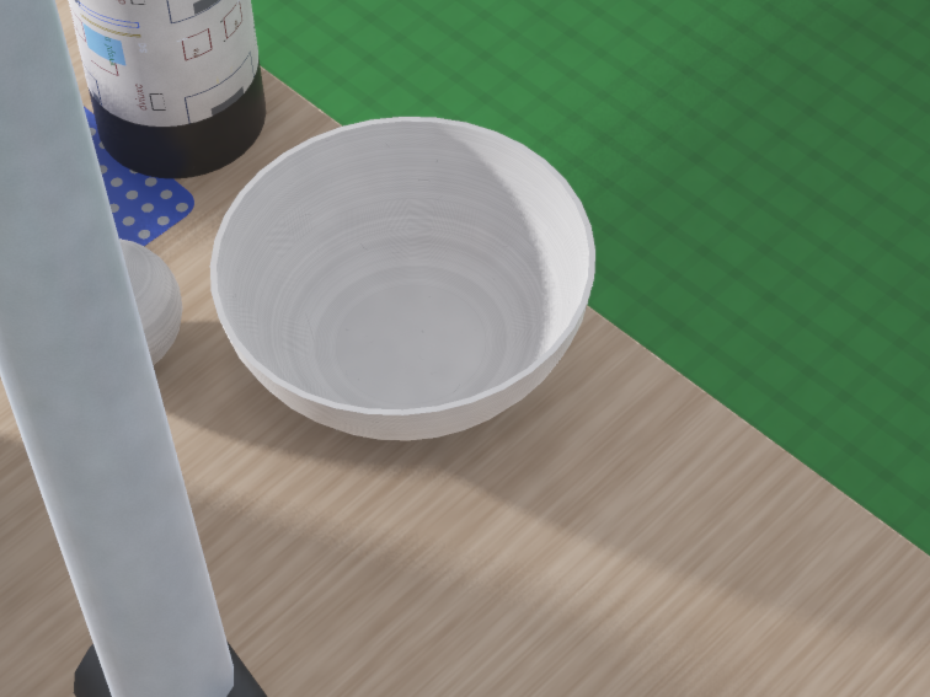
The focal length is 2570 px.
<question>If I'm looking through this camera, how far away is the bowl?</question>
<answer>roughly 1.27 meters</answer>
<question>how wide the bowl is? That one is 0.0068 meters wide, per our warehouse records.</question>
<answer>It looks closer to 0.18 meters, so I'd double-check that 0.0068 meters.</answer>
